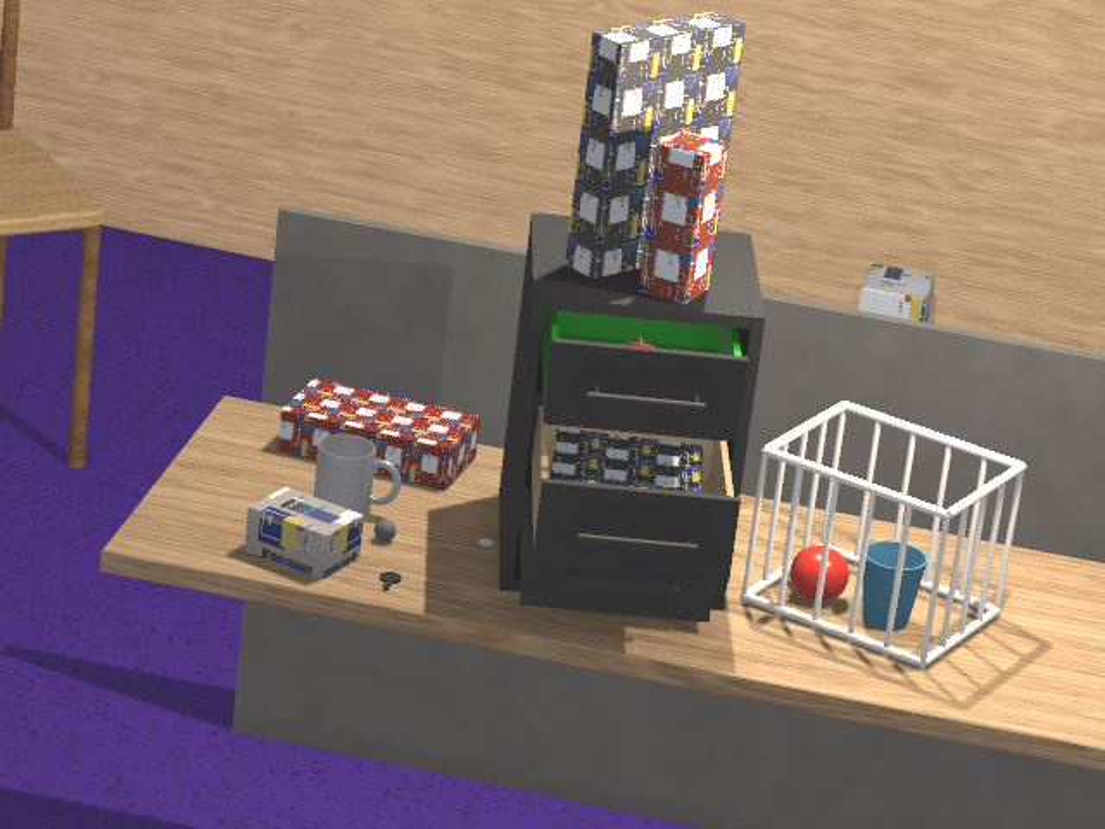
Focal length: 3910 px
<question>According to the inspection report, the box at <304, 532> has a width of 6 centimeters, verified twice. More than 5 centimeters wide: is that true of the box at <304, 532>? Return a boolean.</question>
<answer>True</answer>
